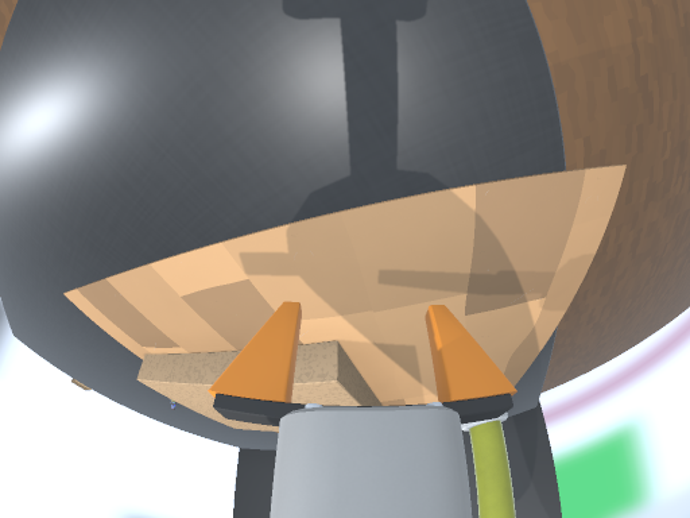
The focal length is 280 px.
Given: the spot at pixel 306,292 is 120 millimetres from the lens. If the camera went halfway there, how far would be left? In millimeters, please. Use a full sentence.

That comes to 60 millimetres.

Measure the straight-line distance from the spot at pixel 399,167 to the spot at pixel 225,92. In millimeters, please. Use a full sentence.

In the real scene, the spot at pixel 399,167 and the spot at pixel 225,92 are separated by 55 millimetres, point to point.

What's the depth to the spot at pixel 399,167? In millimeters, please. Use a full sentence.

Seen from the camera, the spot at pixel 399,167 lies at a depth of 80 millimetres.

